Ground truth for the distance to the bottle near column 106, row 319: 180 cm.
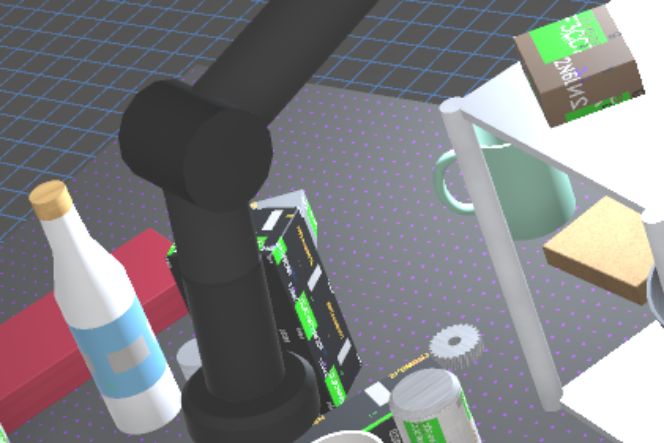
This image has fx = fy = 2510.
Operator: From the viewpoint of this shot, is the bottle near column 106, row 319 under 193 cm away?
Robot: Yes.
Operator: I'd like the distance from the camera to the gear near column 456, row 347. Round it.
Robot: 180 cm.
